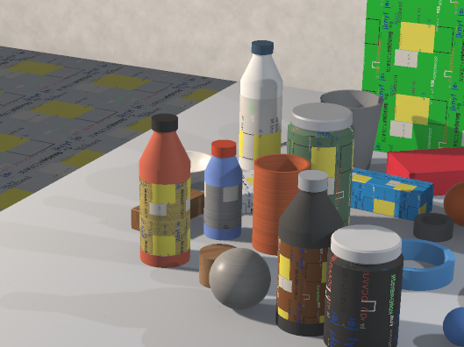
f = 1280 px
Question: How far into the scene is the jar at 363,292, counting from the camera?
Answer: 1.25 m

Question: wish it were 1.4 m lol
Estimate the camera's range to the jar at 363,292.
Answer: 1.25 m

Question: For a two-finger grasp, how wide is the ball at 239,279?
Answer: 0.07 m

